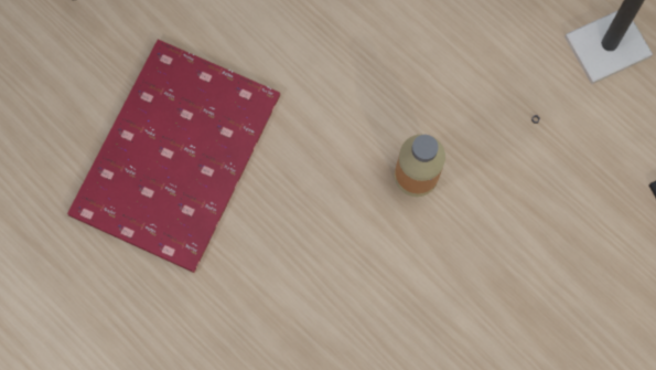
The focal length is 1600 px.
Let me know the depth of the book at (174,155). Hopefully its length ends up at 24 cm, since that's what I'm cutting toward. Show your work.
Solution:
Real size: about 24.7 cm
Opposite edges: (130, 243), (216, 65)
Size in pixels = sqrt((216 - 130)^2 + (243 - 65)^2) = 198 px
Distance from the camera = focal length * real size / size in pixels = 1600 * 24.7 / 198 = 199.6 cm
